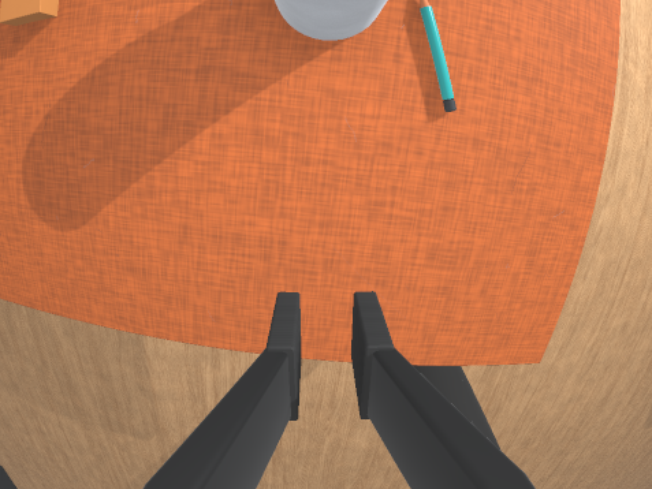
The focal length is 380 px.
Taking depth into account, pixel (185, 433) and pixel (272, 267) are 119.9 centimetres apart.
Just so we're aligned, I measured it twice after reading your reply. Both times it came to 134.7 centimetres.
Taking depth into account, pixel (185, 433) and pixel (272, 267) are 134.7 centimetres apart.
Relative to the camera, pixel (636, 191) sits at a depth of 98.4 centimetres.
